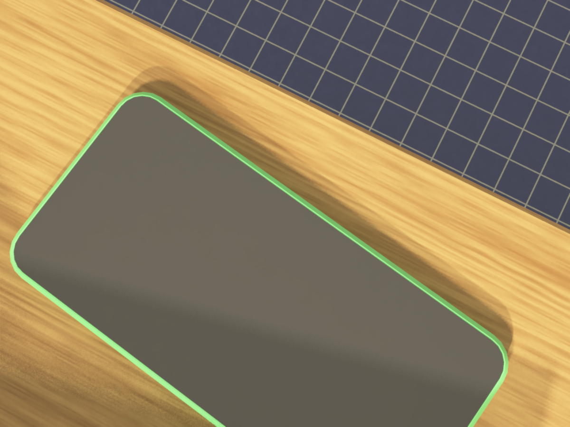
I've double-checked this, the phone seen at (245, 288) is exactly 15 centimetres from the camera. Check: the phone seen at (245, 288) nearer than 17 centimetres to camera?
Yep
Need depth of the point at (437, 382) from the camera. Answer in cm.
14.7 centimetres from the camera.
